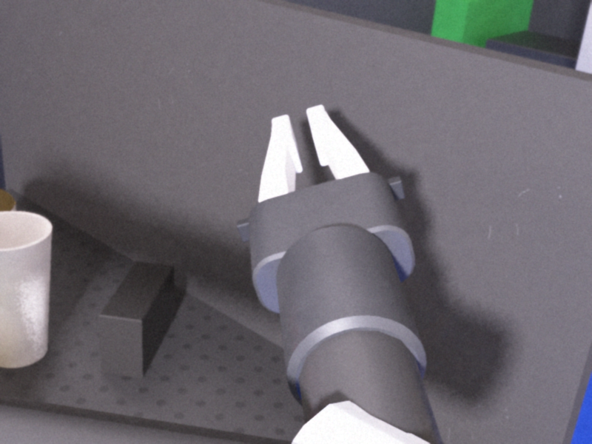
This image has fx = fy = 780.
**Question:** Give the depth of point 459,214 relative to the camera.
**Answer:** Roughly 522 millimetres.

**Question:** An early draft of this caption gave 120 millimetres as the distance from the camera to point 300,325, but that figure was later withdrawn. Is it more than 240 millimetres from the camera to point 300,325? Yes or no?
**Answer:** Yes.

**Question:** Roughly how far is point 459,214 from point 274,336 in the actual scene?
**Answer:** Roughly 236 millimetres.

